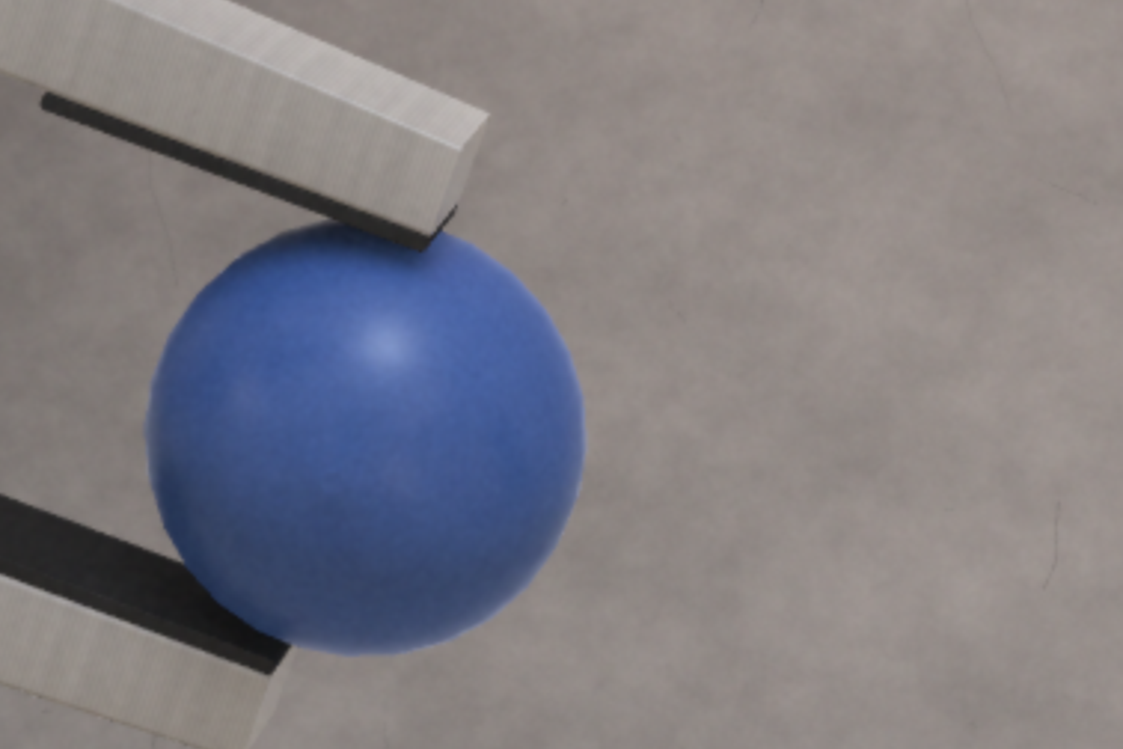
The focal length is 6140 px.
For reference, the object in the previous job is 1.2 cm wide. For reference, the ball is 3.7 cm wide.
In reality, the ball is 3.7 cm wide.
